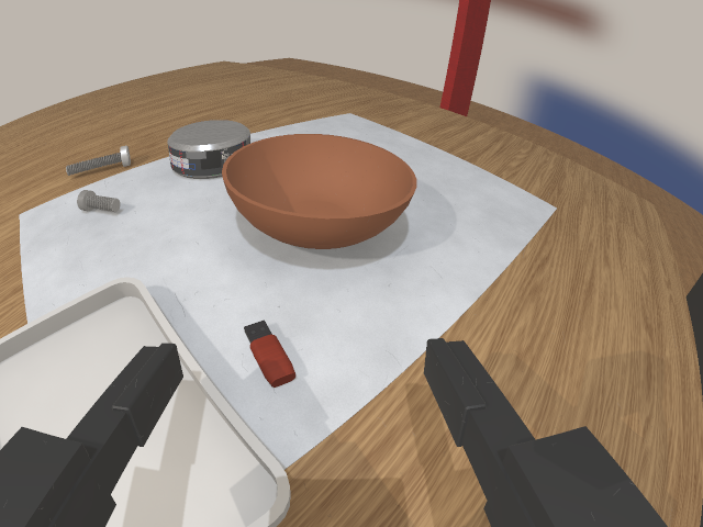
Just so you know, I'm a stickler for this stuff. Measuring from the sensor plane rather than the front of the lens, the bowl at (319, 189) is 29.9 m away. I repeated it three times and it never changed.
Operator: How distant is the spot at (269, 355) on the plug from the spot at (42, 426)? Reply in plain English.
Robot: roughly 12.6 cm
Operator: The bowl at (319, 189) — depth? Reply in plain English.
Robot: Roughly 29.9 cm. The 29.9 m figure must have the wrong number or unit.
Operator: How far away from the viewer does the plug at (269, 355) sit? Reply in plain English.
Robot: Depth: 16.6 cm.
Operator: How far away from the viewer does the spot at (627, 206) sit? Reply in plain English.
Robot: The depth is 41.9 cm.
